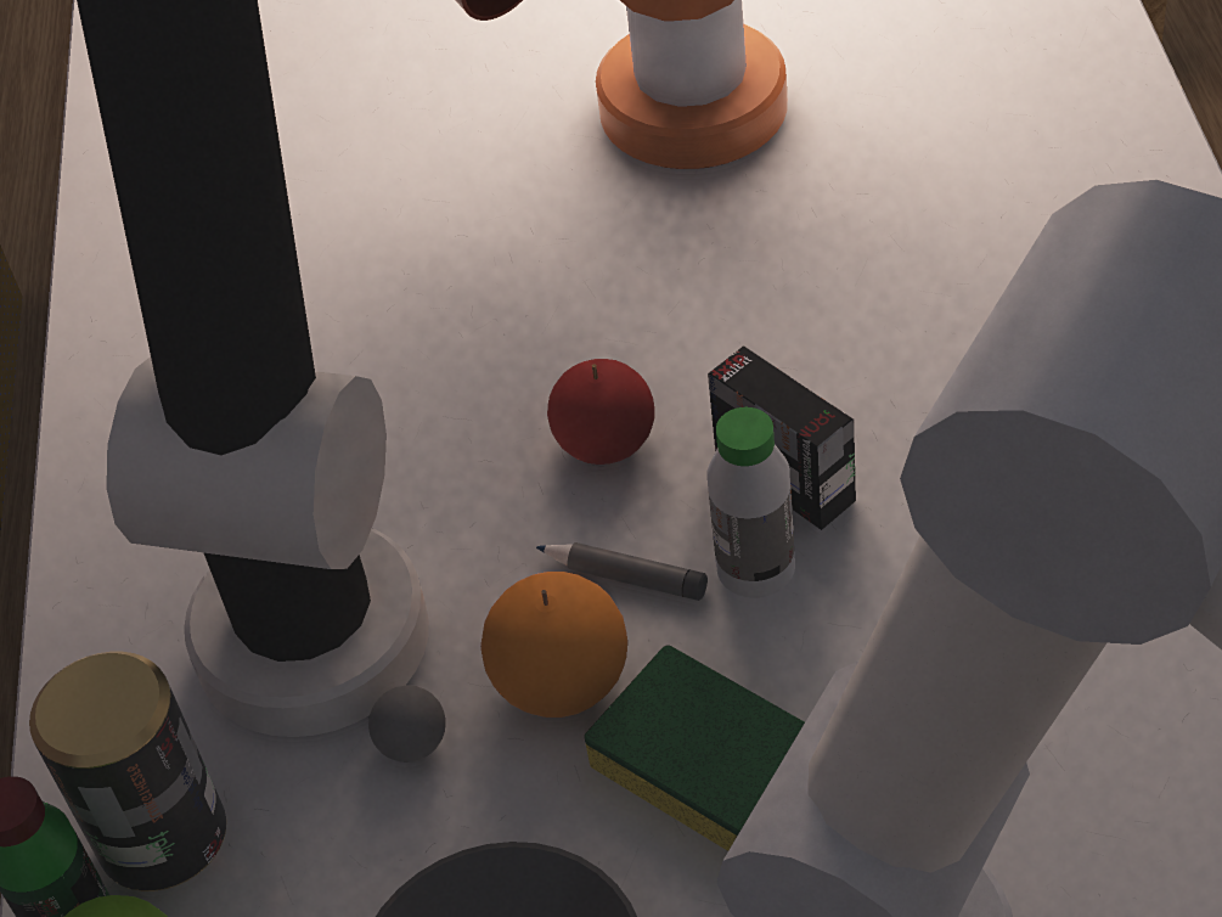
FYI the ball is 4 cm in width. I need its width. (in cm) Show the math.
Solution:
Actual span: about 4.0 cm, as given
There's nothing to calculate: the width is 4.0 cm.
